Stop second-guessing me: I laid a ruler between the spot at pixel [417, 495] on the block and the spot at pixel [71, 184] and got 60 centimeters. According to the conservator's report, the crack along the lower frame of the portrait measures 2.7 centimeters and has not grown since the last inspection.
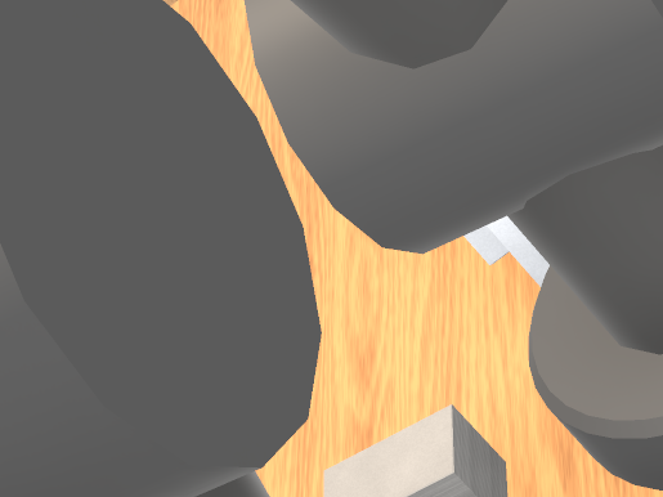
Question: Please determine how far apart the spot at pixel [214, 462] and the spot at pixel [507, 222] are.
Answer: 66.2 centimeters

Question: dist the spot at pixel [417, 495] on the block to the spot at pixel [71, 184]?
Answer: 60 centimeters

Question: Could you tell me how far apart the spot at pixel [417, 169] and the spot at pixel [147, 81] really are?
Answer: 39.8 centimeters

